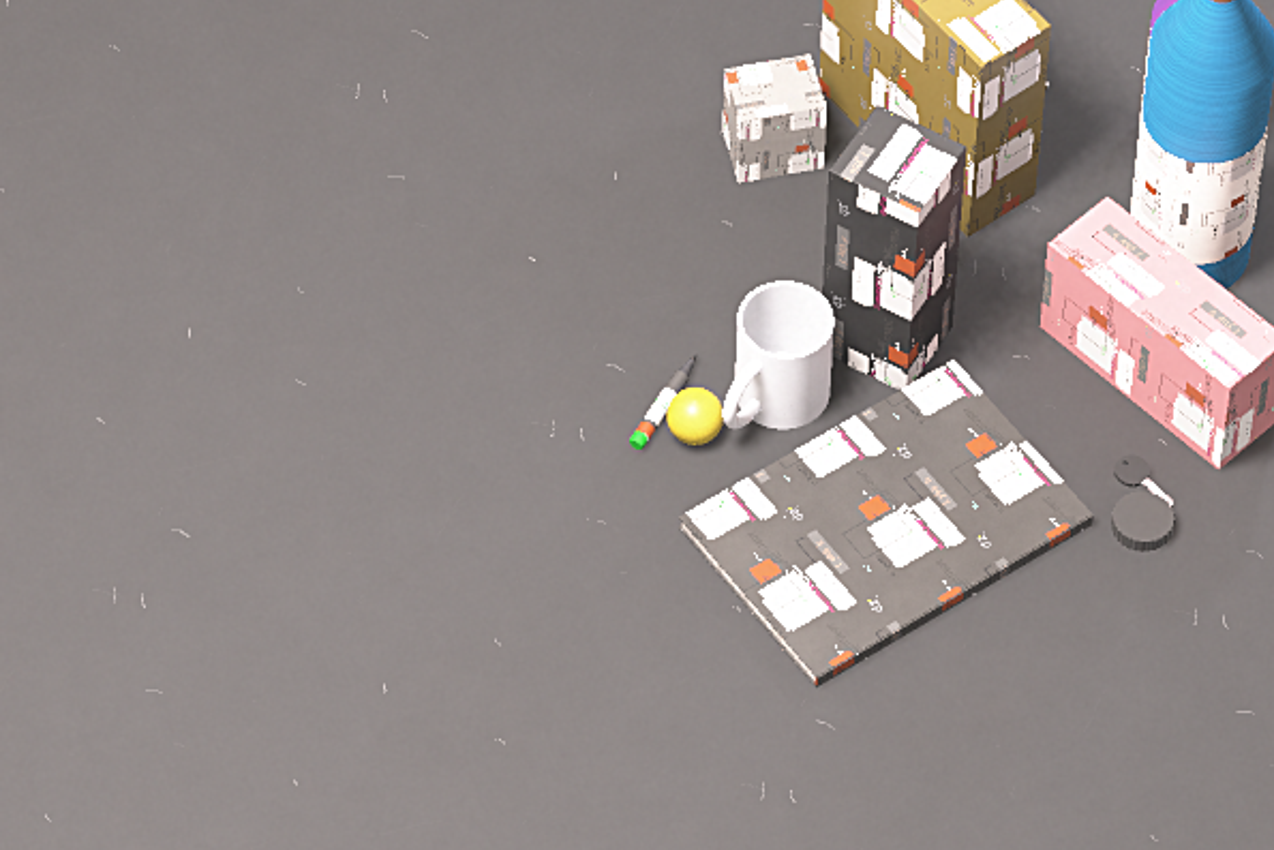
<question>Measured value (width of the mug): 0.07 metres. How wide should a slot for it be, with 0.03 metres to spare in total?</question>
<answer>0.1 metres</answer>
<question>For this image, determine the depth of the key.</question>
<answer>5.2 metres</answer>
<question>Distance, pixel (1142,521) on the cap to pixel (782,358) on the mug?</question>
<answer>0.3 metres</answer>
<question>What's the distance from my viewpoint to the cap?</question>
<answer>5.16 metres</answer>
